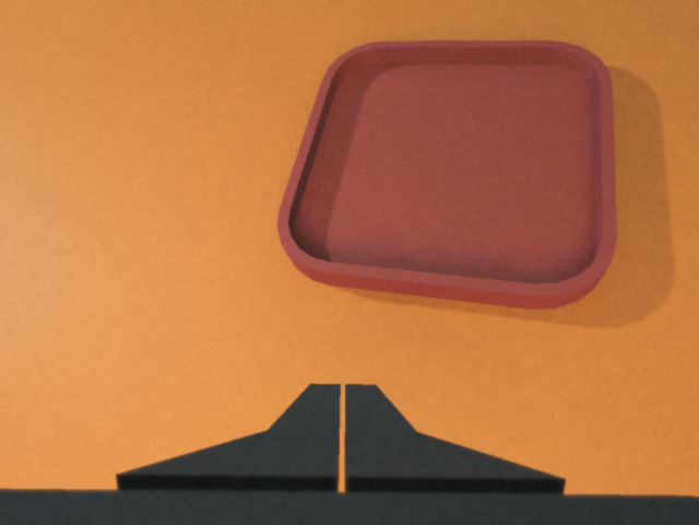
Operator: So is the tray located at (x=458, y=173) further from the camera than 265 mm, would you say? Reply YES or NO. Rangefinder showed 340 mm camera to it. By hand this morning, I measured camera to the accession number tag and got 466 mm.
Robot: YES.
